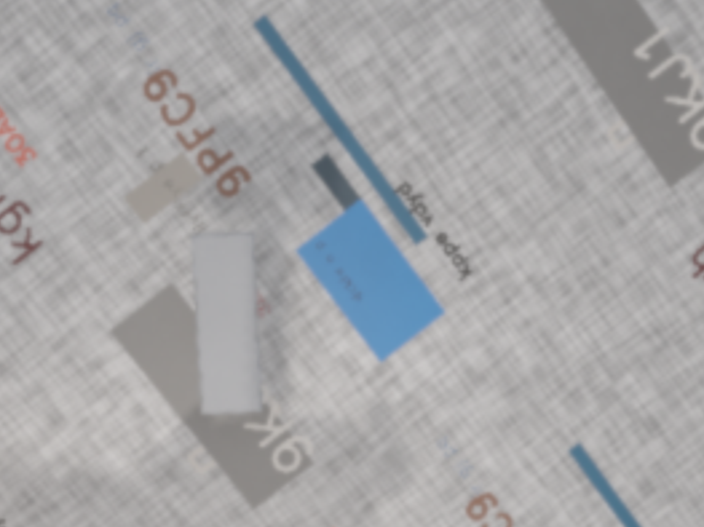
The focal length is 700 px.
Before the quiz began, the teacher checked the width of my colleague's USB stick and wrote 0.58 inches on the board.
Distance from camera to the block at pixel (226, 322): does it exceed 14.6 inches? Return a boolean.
False
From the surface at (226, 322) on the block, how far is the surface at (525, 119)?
6.4 inches
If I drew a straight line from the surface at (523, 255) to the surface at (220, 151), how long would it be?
5.7 inches
